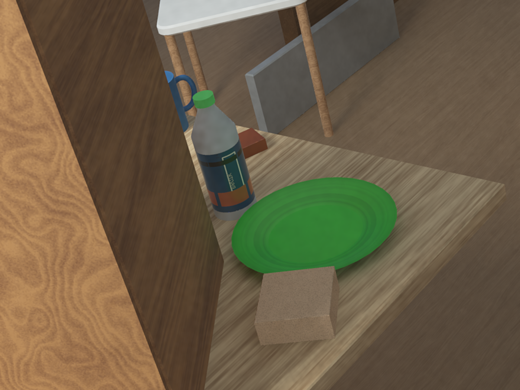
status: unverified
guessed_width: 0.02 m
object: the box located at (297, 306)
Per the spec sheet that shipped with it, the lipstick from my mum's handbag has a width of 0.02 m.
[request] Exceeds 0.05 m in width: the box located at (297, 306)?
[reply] yes
